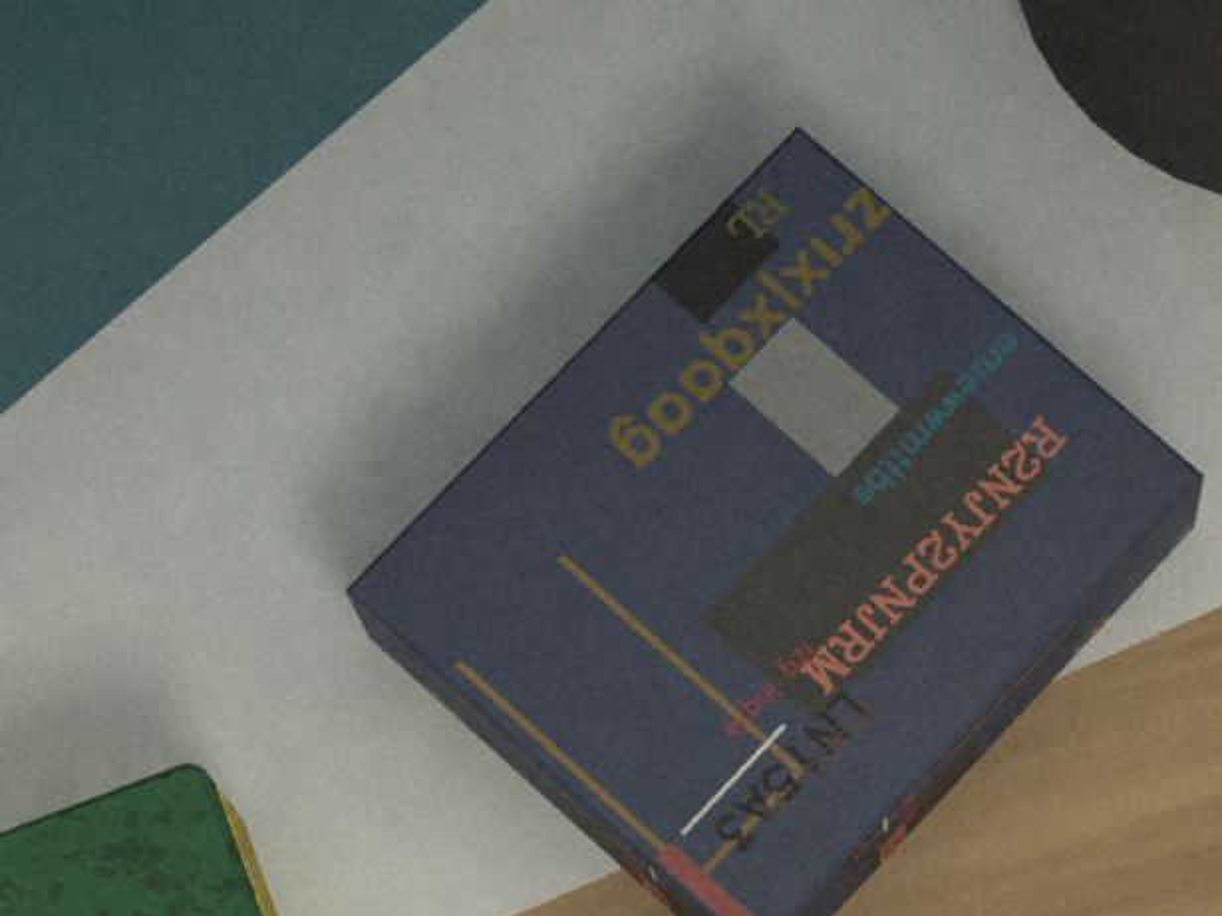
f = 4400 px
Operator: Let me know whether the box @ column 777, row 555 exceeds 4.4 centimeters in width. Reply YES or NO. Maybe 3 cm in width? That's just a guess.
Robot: YES
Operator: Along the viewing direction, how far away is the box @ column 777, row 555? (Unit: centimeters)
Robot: I'd say 55.7 centimeters.
